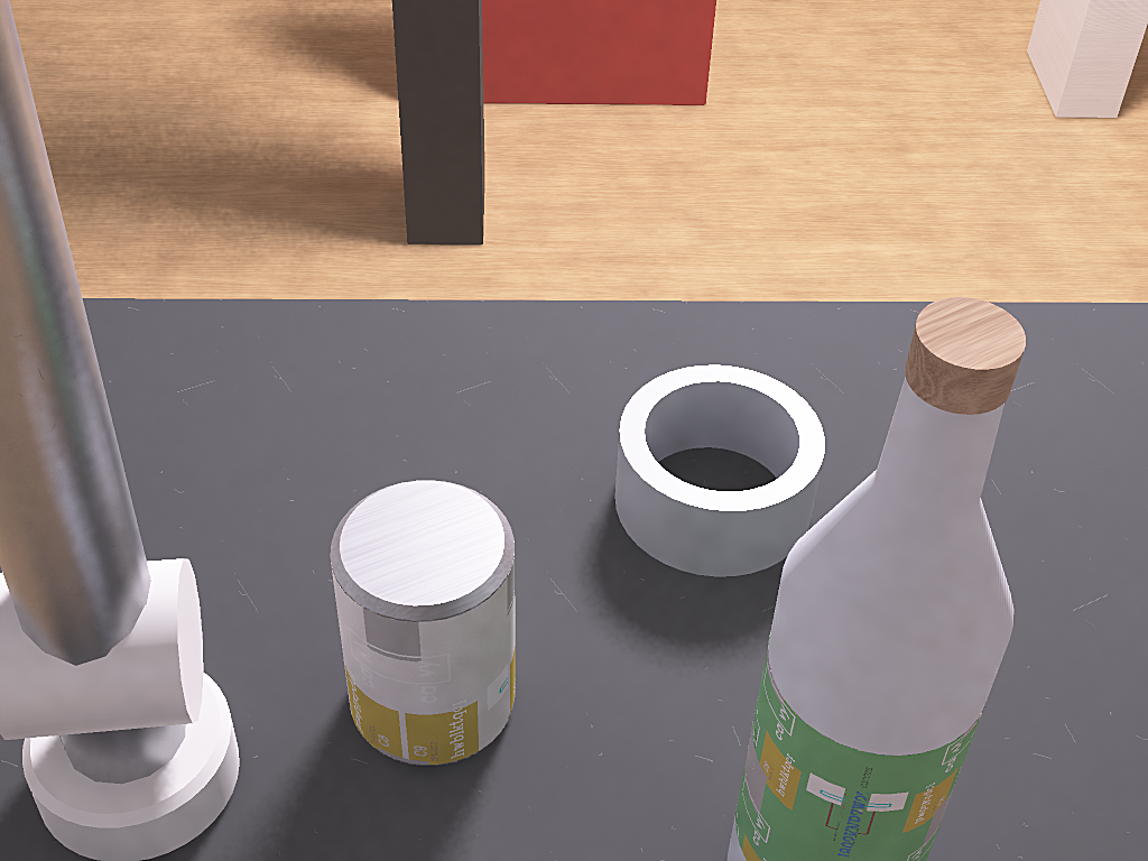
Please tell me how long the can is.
12.5 cm

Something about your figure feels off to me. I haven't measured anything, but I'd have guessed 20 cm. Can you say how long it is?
12.5 cm

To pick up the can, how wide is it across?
7.1 cm

